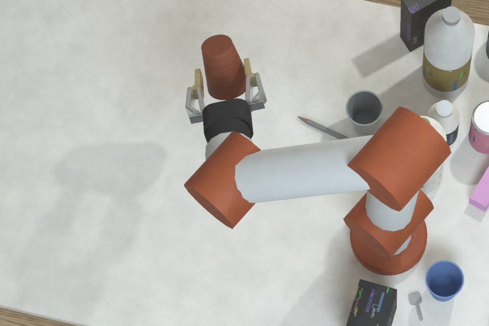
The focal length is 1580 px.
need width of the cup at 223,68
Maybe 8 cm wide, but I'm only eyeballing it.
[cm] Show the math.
Depth ≈ 272.7 cm
Endpoints: (205, 70), (243, 64)
Apparent size = sqrt((243 - 205)^2 + (70 - 64)^2) = 38 px
True size = depth * apparent size / focal length = 272.7 * 38 / 1580 = 6.6 cm
